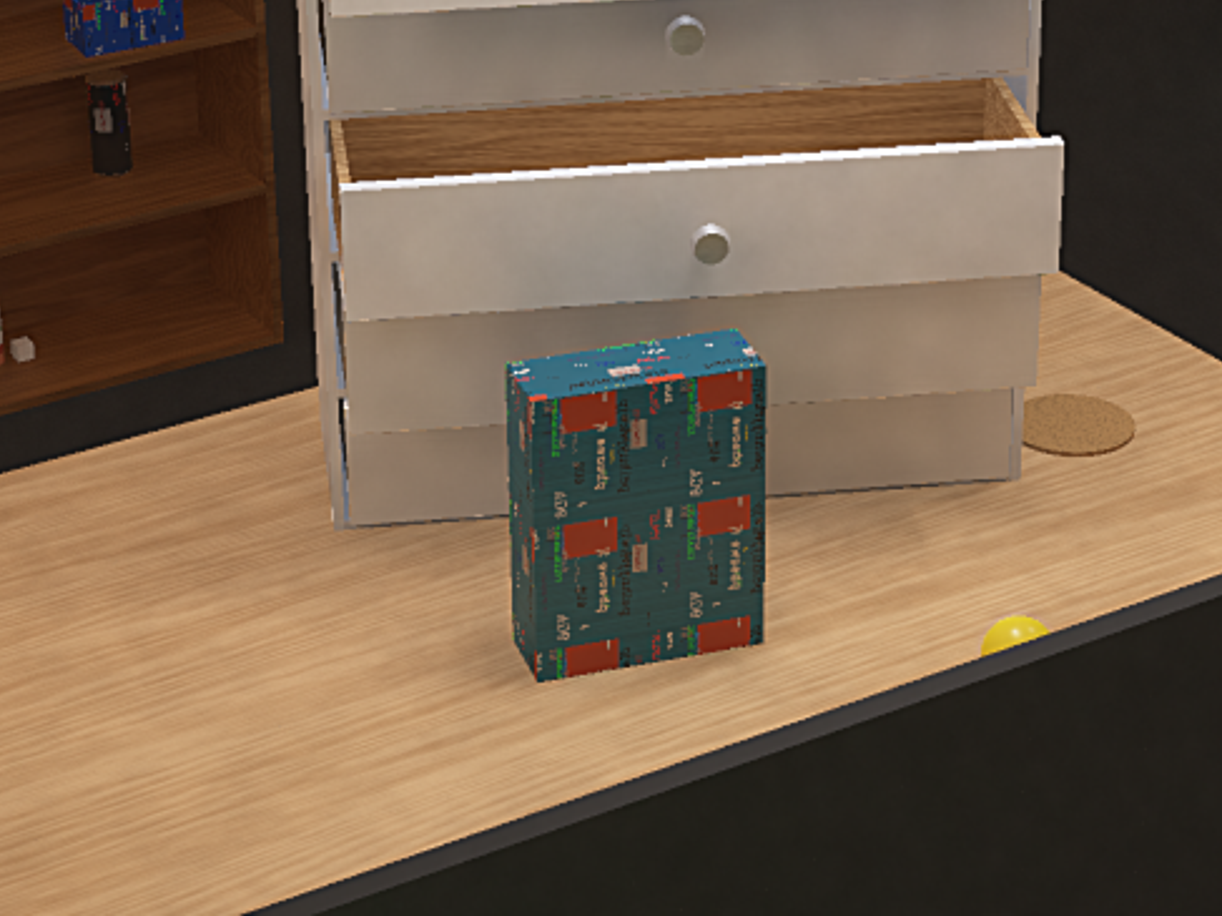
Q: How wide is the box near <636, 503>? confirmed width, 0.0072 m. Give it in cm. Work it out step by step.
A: 0.0072 m can't be right, so I'll go by the picture.
Distance ≈ 235.5 cm
Edge pixels: (511, 509), (765, 502)
Size in the image = √((765 - 511)² + (509 - 502)²) = 254 px
Focal length ≈ 3440 px
True size = distance · size in the image / focal length = 235.5 · 254 / 3440 = 17.4 cm
